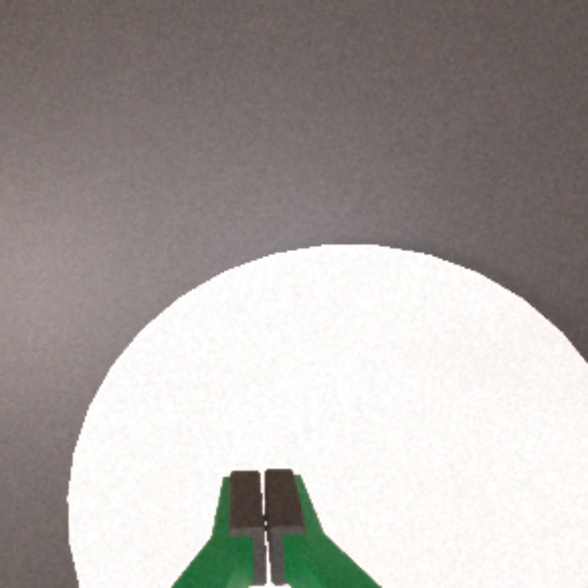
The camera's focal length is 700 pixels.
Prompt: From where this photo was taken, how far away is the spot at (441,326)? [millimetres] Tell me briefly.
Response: Somewhere near 282 millimeters.

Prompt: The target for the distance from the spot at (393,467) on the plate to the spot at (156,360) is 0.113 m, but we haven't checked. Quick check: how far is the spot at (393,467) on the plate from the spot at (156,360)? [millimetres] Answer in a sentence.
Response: My estimate is 109 millimeters.

